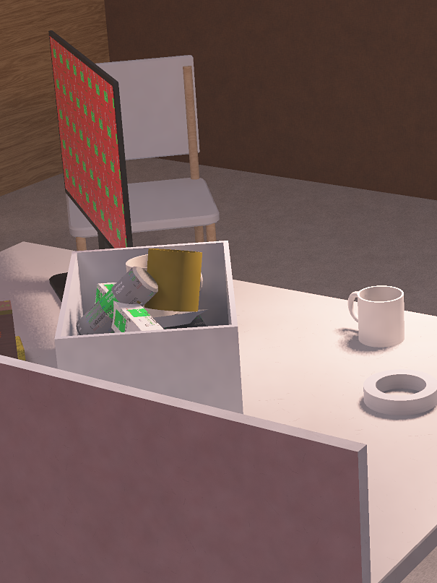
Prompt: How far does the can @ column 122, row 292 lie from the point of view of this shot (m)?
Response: Estimated at 2.15 m.

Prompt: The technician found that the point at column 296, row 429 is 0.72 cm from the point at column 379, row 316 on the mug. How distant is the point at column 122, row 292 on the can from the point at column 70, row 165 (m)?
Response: ~0.68 m

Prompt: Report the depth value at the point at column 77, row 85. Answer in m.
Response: Roughly 2.57 m.

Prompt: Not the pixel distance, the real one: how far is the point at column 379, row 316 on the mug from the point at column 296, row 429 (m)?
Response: That 0.72 cm doesn't fit this picture. I'd estimate 0.72 m.

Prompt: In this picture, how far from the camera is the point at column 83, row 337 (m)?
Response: Looks like 2.03 m.

